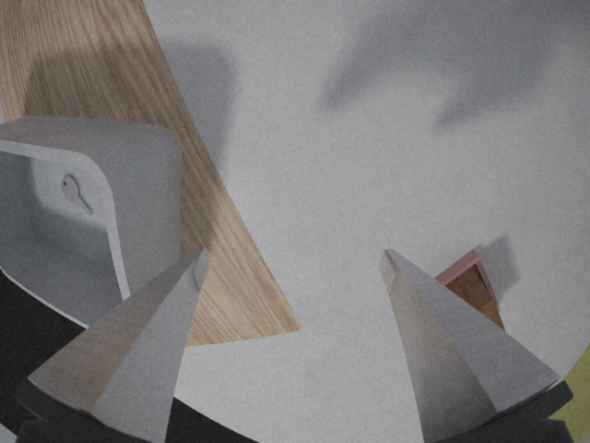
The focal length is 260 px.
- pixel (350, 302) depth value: 21 cm
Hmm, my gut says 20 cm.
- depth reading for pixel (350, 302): 21 cm
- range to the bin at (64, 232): 19 cm
